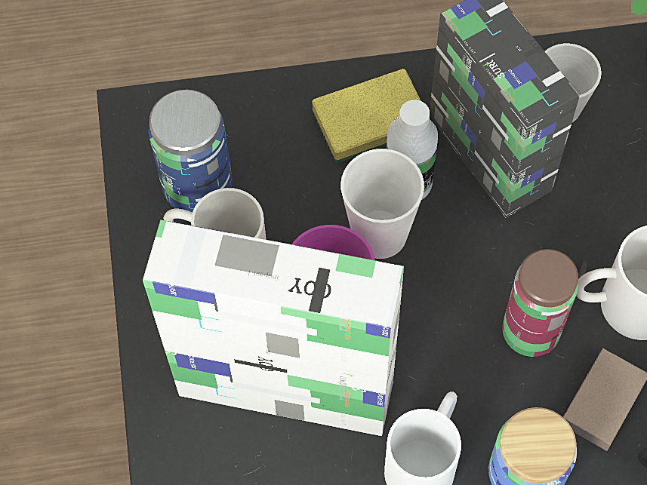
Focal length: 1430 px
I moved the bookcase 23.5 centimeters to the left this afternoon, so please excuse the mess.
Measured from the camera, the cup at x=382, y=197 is 151.6 centimeters away.
